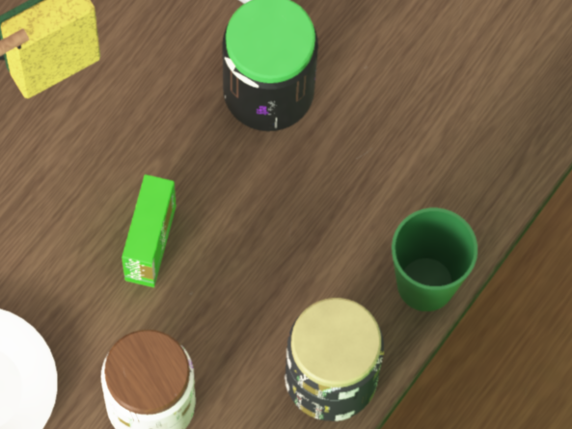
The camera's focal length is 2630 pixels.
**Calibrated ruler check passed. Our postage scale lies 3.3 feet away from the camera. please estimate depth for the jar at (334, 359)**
roughly 7.5 feet

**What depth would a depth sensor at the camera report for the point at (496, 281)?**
roughly 10.1 feet

